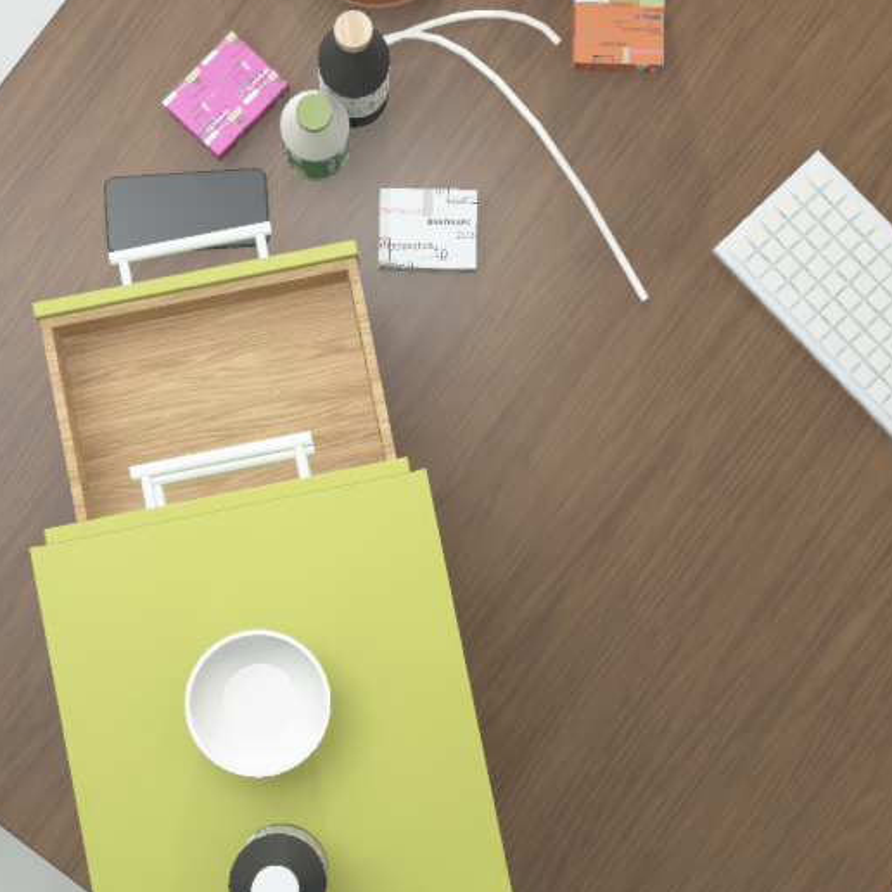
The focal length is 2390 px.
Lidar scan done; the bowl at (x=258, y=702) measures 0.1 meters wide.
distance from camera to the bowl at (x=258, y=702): 1.7 meters
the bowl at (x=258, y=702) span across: 0.1 meters
